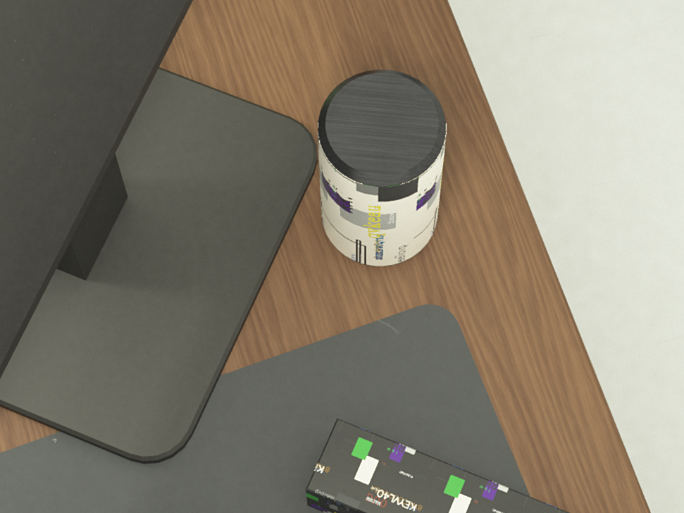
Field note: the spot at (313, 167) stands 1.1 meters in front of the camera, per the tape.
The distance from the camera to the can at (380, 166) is 0.974 meters.
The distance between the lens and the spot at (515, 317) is 1.076 meters.
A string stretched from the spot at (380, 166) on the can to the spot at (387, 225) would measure 0.059 meters.
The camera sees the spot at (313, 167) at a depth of 1.1 meters.
